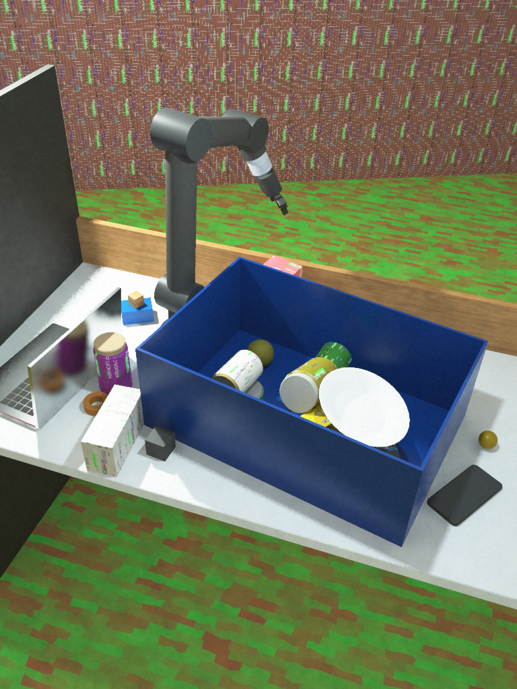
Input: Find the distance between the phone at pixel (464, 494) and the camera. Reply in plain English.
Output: The distance from the camera to the phone at pixel (464, 494) is 1.36 m.
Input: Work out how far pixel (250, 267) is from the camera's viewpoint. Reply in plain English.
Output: The camera depth at pixel (250, 267) is 1.61 m.
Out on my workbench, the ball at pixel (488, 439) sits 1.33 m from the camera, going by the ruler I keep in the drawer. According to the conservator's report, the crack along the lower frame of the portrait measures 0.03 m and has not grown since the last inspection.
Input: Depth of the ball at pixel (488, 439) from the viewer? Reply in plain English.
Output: Along the camera's viewing axis, the ball at pixel (488, 439) is 1.33 m out.
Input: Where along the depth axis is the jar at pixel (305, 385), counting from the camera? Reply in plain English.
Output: The range from the camera to the jar at pixel (305, 385) is 1.22 m.
